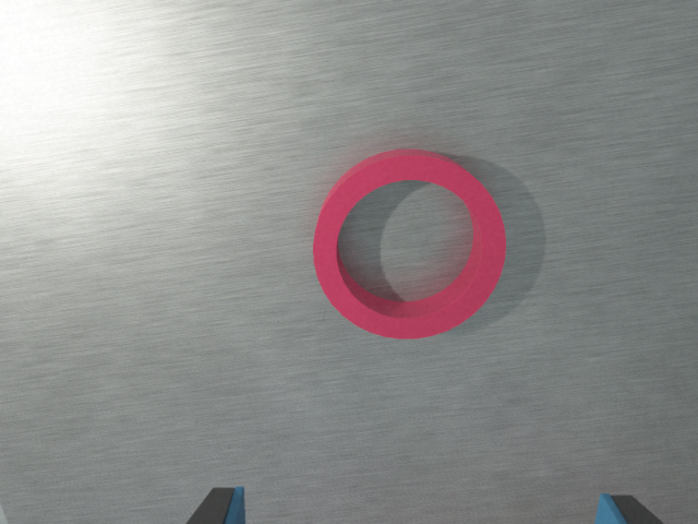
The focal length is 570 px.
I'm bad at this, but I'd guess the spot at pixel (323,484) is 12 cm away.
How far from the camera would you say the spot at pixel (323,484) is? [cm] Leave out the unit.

37.4

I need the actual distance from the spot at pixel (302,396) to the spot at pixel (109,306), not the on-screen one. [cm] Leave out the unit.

12.7

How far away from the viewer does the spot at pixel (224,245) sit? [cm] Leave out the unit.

32.1

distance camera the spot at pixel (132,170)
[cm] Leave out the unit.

30.8

